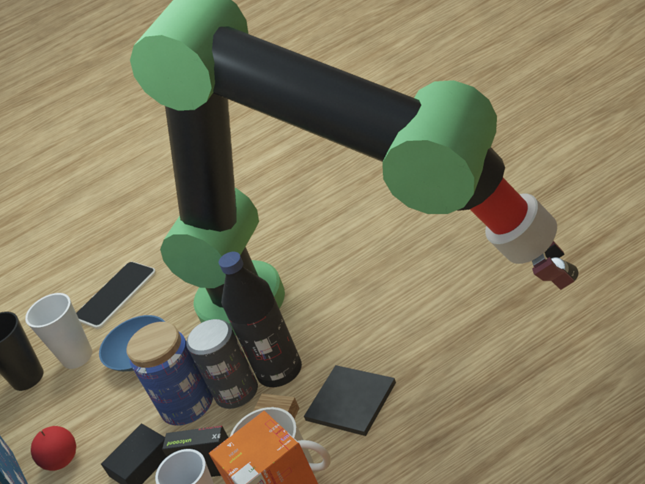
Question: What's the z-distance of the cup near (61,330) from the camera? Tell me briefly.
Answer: Approximately 149.8cm.

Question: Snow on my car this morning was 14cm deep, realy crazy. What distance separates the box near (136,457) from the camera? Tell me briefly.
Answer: 132.9cm from the camera.

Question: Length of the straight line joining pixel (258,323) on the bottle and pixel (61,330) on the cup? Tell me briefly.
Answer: Looks like 36.1cm.

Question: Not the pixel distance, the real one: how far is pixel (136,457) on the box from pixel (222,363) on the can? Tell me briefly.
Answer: About 17.3cm.

